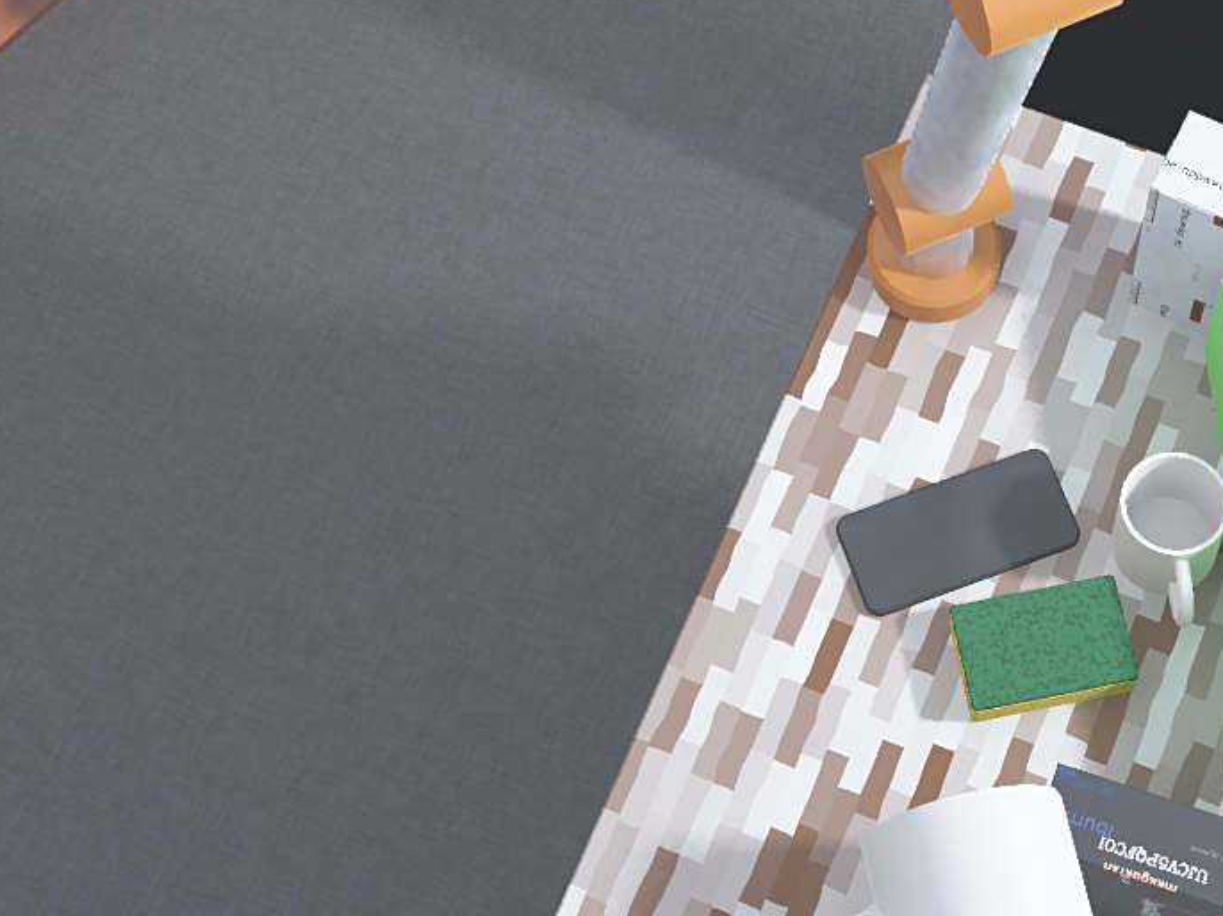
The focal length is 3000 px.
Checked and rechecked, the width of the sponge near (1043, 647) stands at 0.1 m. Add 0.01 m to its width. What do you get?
0.11 m.

